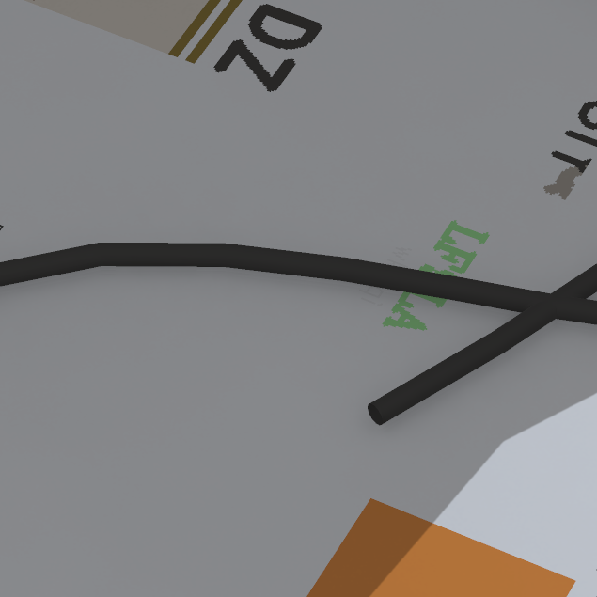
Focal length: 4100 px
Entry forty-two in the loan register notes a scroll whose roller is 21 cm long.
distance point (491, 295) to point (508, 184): 4 cm
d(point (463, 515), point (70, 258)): 10 cm
